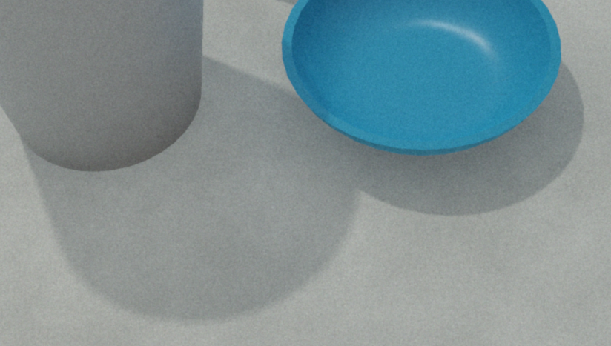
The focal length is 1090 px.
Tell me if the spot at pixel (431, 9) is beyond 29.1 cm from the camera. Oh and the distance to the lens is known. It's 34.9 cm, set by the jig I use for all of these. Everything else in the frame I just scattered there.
Yes

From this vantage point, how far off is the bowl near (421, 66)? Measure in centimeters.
~33.8 cm

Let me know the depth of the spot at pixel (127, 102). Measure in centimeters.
~29.7 cm

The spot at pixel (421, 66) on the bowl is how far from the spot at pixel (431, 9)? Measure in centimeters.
~2.3 cm

